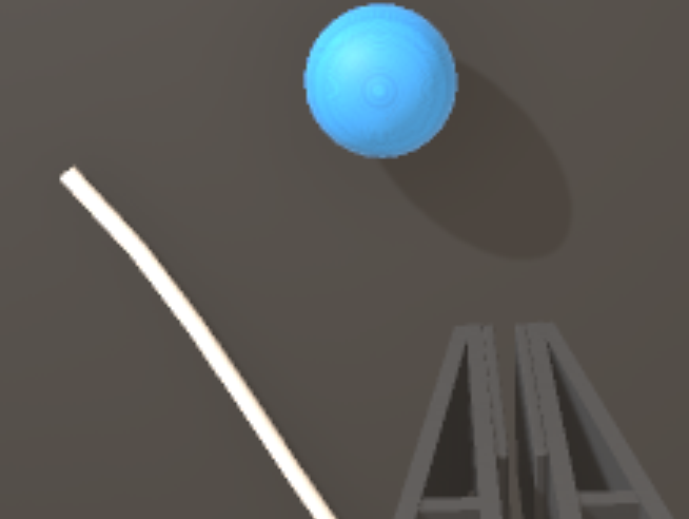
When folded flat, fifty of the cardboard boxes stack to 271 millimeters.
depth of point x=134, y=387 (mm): 438
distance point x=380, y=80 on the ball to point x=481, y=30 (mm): 58
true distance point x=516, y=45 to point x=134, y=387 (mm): 179
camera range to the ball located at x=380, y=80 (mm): 359
